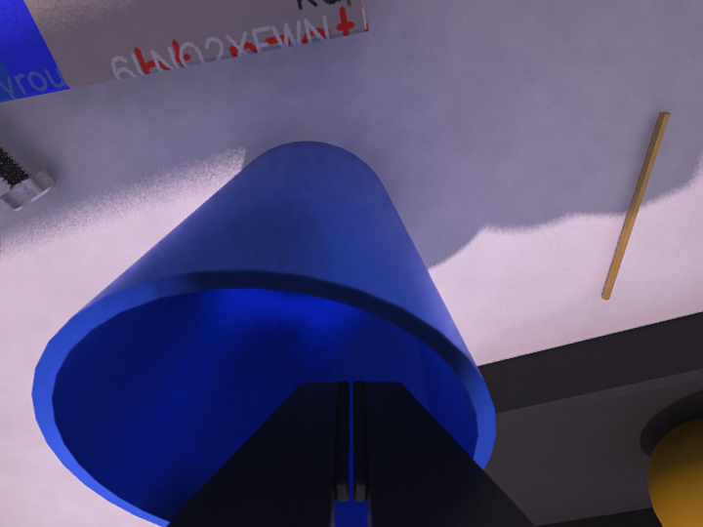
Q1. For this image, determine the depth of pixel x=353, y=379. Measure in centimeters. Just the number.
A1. 12.4

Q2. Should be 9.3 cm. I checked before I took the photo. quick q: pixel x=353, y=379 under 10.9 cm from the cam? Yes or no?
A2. Yes

